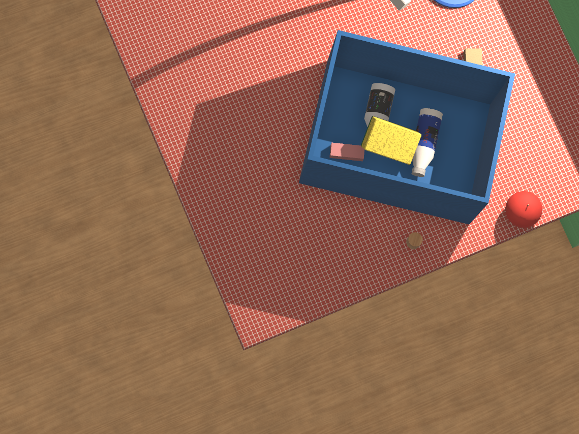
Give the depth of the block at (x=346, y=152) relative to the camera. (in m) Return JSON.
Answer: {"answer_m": 3.73}
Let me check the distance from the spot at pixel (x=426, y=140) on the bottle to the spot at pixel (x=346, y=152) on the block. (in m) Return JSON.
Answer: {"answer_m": 0.18}
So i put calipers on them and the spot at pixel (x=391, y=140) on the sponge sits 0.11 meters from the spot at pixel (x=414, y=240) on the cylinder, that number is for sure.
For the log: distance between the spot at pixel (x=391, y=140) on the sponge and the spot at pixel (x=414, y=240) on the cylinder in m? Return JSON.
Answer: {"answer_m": 0.11}
